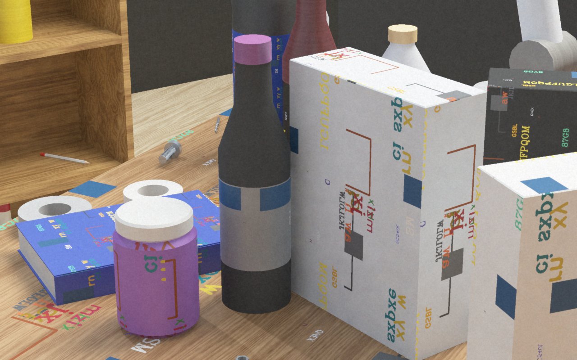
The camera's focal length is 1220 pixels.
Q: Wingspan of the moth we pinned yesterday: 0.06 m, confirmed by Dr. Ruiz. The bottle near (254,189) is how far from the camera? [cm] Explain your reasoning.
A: Physical size ≈ 23.5 cm
Edges: (254, 34), (254, 313)
Apparent size = 313 - 34 = 279 px
Depth = focal length × physical size / apparent size = 1220 × 23.5 / 279 = 102.8 cm
